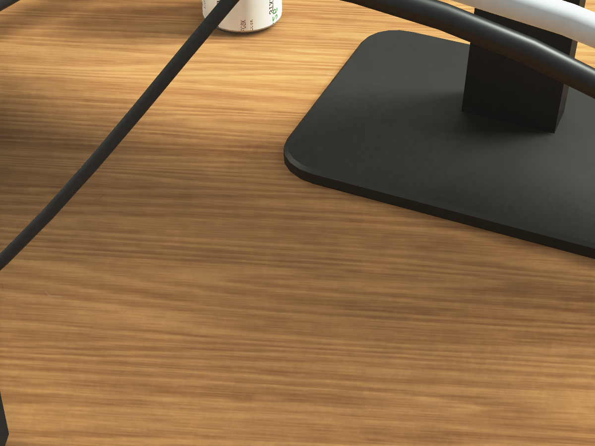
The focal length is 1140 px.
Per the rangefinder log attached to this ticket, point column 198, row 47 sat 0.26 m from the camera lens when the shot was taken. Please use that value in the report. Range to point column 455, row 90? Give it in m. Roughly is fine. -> 0.55 m
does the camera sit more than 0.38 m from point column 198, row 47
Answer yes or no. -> no
